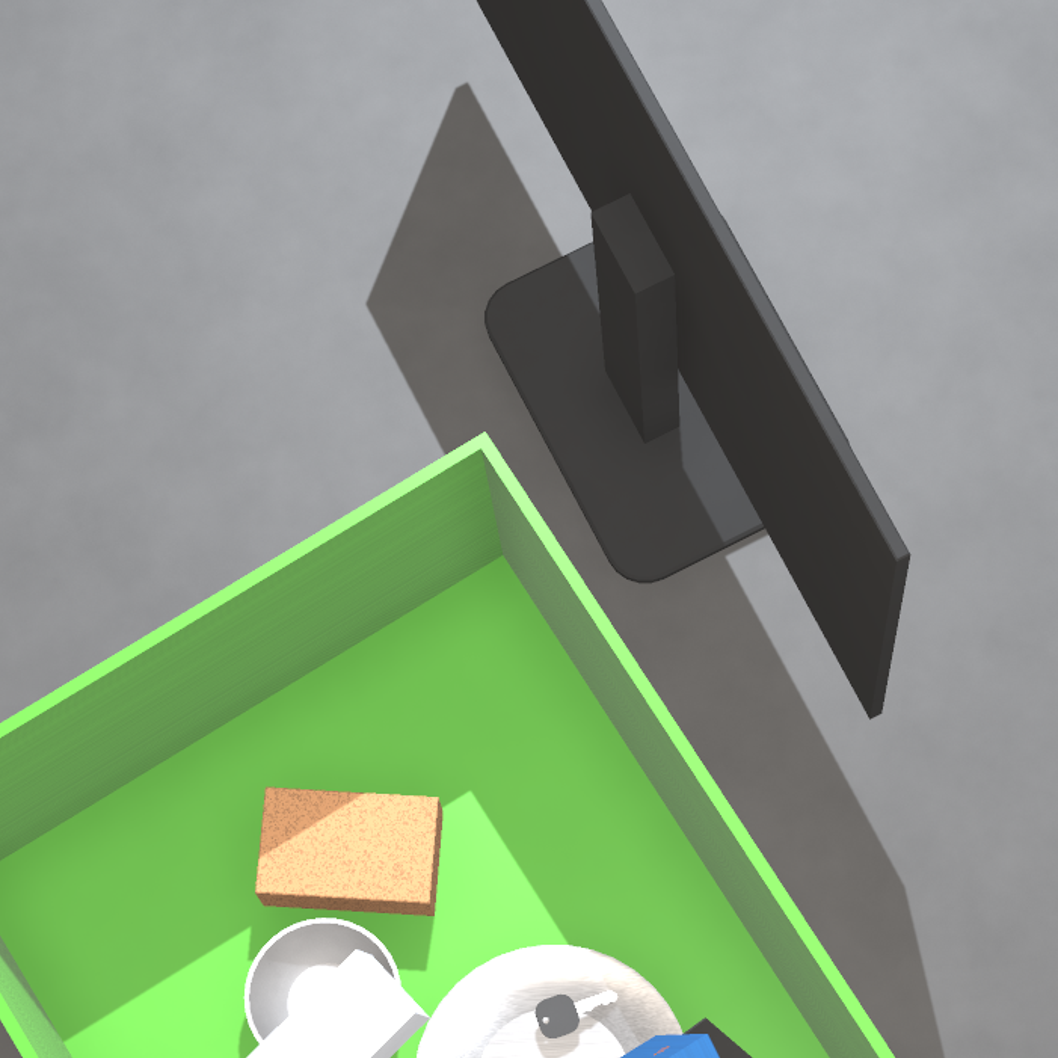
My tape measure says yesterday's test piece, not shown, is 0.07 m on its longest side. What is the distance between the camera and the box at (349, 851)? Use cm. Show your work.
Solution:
Actual size ≈ 10.8 cm
Edge pixels: (259, 846), (439, 856)
Apparent size = √((439 - 259)² + (856 - 846)²) = 180 px
Focal length ≈ 3610 px
Depth = focal length · actual size / apparent size = 3610 · 10.8 / 180 = 216.6 cm
